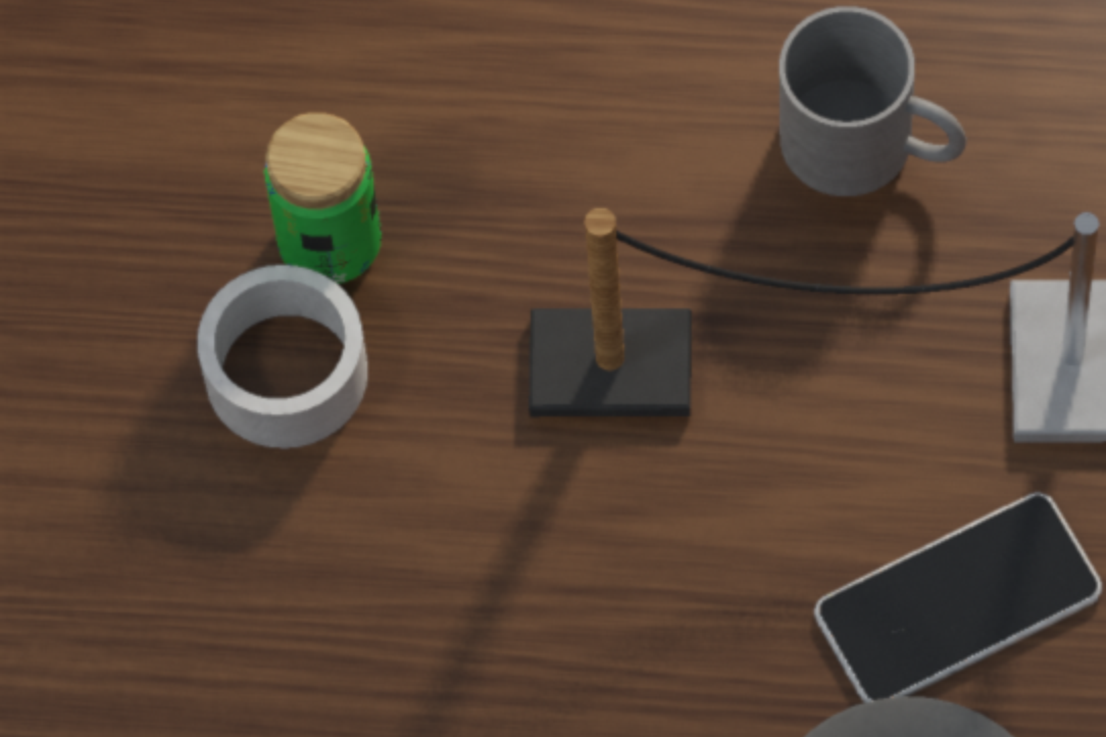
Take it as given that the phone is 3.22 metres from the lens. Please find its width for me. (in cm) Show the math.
Distance from the camera = 322.0 cm (as stated)
Endpoints: (931, 545), (986, 656)
Apparent size = √((986 - 931)² + (656 - 545)²) = 124 px
Focal length ≈ 5610 px
Actual size = distance from the camera × apparent size / focal length = 322.0 × 124 / 5610 = 7.1 cm
